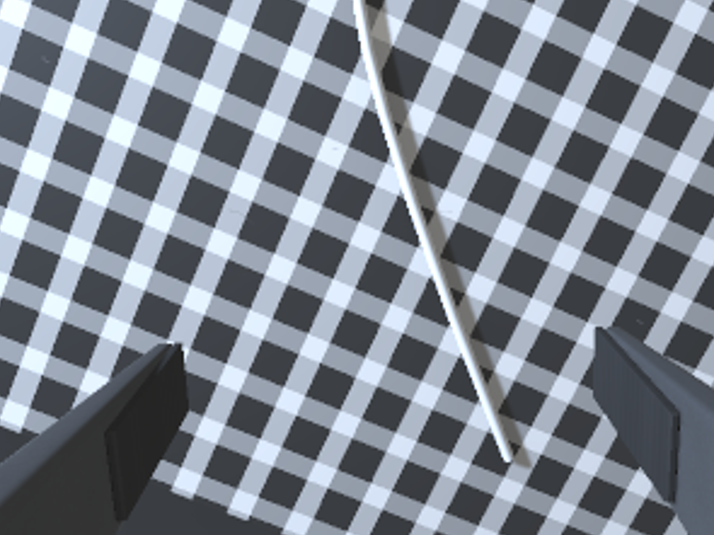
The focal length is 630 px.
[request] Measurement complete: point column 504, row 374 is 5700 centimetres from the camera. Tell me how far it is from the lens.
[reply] About 25.9 centimetres, going by the photo. Is 5700 centimetres a typo?
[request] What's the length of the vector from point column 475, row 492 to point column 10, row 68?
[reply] 24.6 centimetres
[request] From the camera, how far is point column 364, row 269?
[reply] 24.7 centimetres
